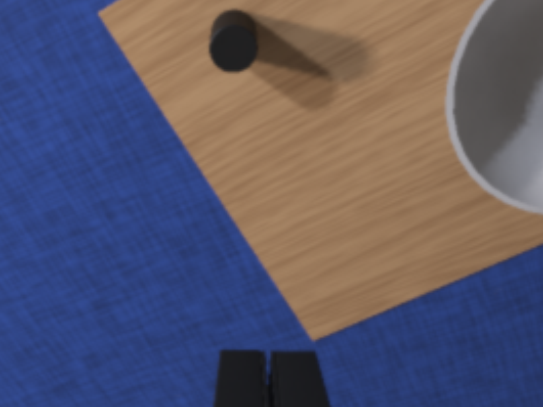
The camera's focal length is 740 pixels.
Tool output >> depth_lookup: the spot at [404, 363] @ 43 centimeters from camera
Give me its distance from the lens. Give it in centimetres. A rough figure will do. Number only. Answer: 43
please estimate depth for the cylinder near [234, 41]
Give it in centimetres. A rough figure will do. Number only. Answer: 31
